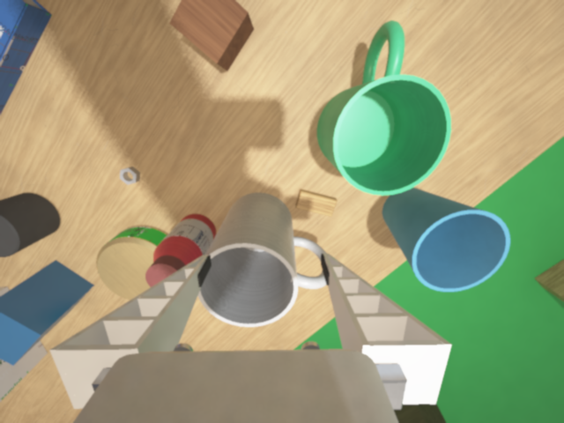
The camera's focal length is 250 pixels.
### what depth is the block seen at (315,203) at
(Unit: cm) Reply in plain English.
It's 26.8 cm away.

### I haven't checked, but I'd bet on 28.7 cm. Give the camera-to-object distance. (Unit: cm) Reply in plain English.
Maybe 26.8 cm.

